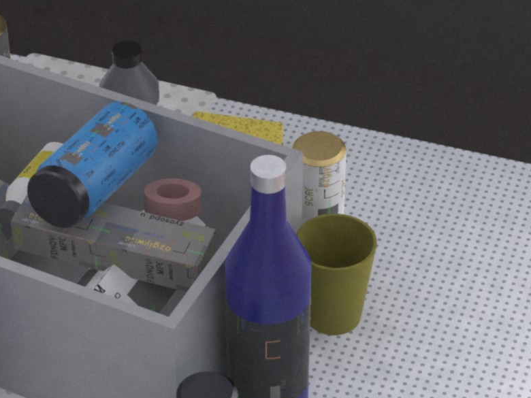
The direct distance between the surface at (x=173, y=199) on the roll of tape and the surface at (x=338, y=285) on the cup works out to 0.18 meters.
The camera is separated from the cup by 1.79 meters.
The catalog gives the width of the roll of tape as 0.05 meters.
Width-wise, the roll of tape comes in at 0.05 meters.
